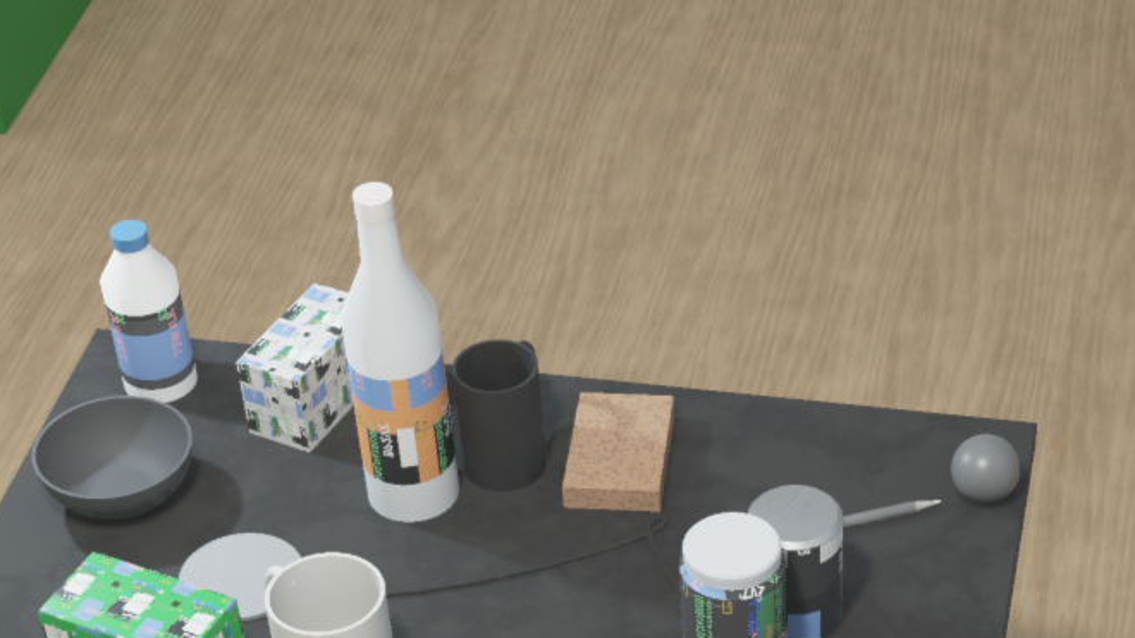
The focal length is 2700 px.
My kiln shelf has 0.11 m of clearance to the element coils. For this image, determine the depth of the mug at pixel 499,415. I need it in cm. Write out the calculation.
Physical span ≈ 6.9 cm
Edges: (457, 420), (541, 410)
Span in the image = sqrt((541 - 457)^2 + (420 - 410)^2) = 85 px
Depth = focal length * physical span / span in the image = 2700 * 6.9 / 85 = 219.2 cm
